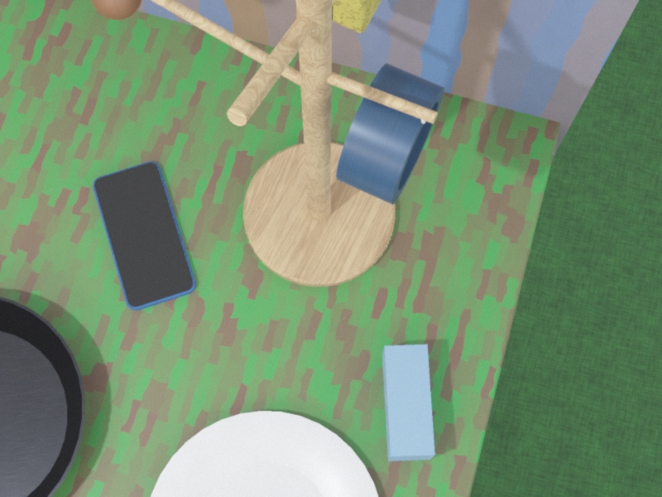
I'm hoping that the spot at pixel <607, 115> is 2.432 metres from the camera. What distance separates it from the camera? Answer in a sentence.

The spot at pixel <607, 115> has a depth from the camera of 2.071 metres.

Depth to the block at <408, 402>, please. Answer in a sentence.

The block at <408, 402> sits 0.983 metres from the camera.

